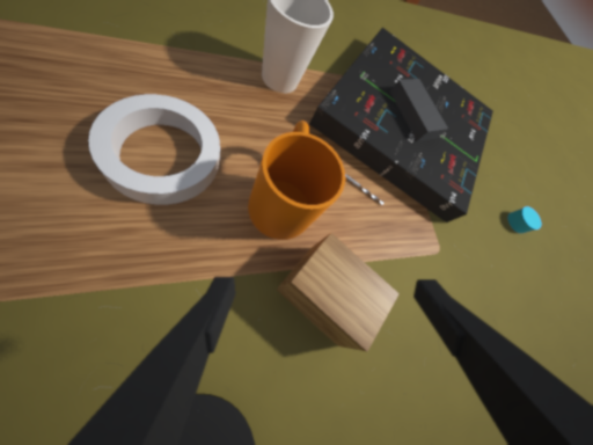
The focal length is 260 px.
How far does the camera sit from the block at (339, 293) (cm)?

21.4

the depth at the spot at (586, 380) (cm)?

32.9

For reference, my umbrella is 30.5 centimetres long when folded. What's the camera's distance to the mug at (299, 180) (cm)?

28.1

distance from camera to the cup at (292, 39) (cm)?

27

